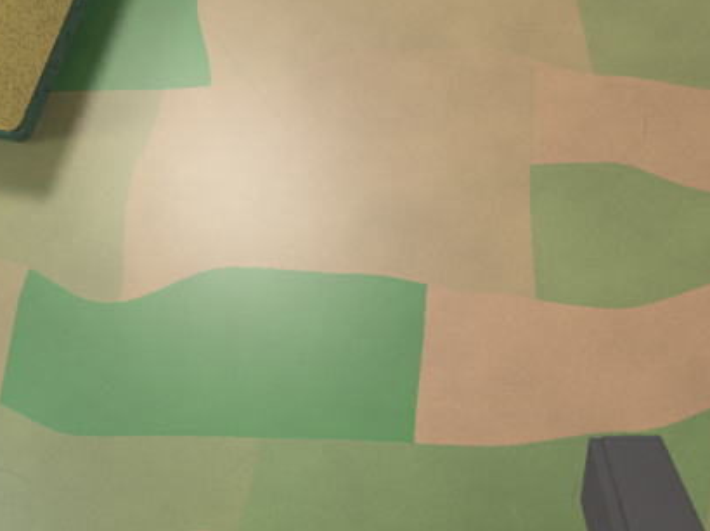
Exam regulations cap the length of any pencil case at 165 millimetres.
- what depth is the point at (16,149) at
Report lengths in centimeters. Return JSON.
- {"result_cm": 24.8}
